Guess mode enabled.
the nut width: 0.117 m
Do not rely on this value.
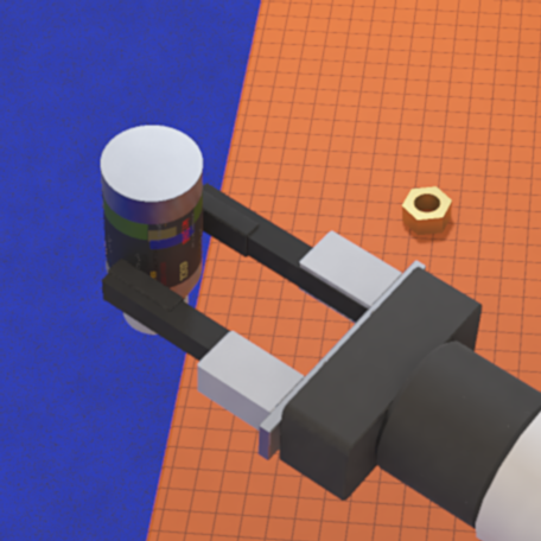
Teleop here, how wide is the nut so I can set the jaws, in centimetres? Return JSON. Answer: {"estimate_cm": 2.9}
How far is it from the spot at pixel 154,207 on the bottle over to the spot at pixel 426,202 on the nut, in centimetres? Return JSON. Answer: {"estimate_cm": 38.5}
